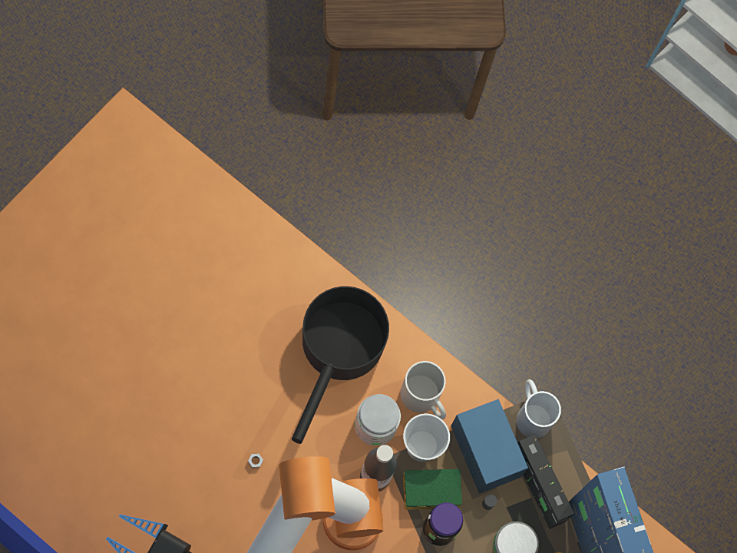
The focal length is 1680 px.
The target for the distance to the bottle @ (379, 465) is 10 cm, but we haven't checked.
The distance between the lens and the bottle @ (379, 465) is 312 cm.
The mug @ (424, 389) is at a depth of 336 cm.
